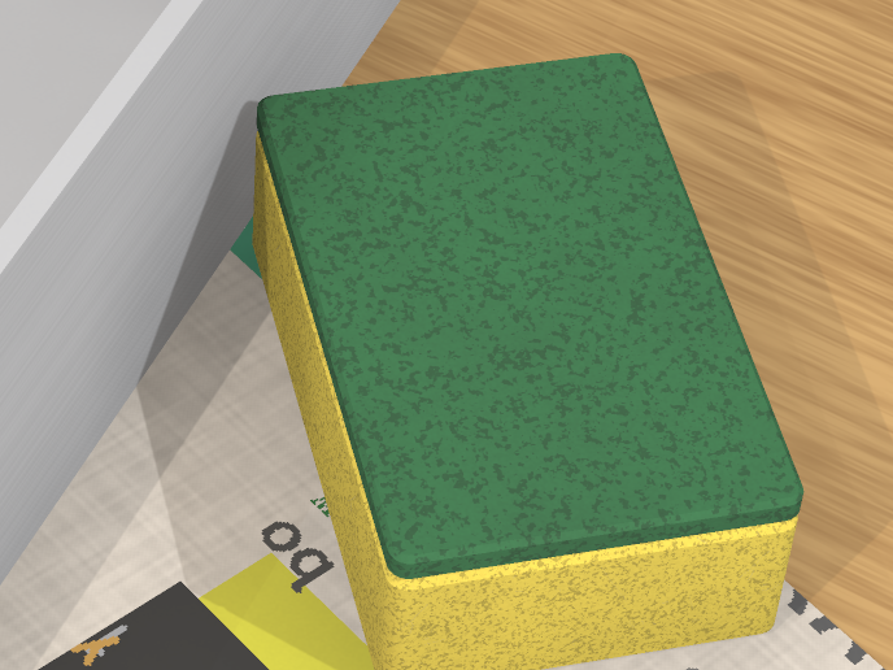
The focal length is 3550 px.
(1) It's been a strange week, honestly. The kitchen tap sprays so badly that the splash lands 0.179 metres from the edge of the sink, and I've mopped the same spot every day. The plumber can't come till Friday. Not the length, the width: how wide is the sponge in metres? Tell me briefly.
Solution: roughly 0.079 metres
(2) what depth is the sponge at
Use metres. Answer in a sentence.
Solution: The camera is 0.607 metres from the sponge.
